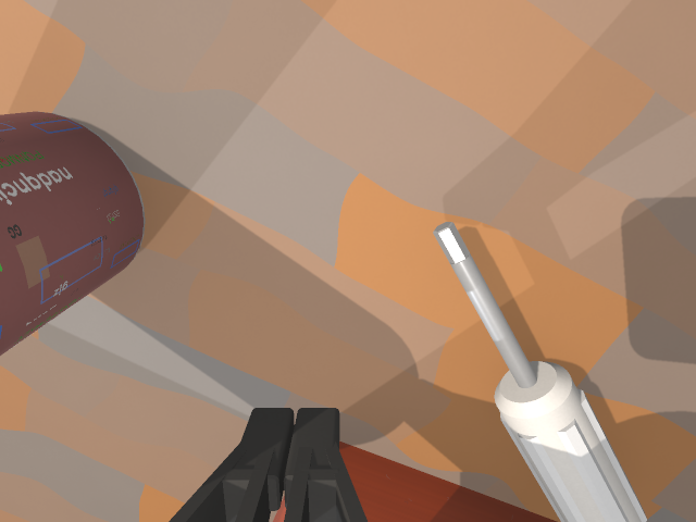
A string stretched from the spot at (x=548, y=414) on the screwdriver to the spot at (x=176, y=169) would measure 5 inches.
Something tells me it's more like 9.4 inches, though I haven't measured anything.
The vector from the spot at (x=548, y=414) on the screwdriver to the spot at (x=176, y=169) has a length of 5 inches.
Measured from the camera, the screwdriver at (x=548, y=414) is 4.8 inches away.
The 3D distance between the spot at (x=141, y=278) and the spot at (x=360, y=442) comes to 3.8 inches.
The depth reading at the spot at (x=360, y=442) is 6.4 inches.
